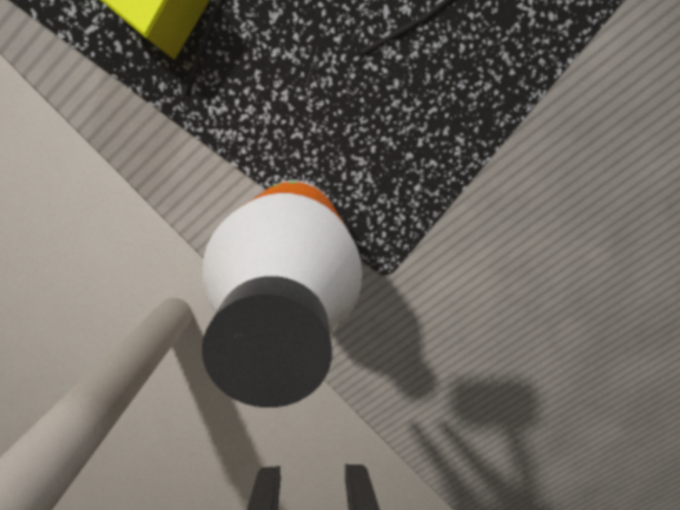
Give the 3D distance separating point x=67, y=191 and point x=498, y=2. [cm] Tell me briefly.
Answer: 92.5 centimetres or so.
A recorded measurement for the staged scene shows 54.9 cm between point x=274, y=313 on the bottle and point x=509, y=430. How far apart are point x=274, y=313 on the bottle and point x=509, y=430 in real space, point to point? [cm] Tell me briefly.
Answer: It comes to 54.9 centimetres.
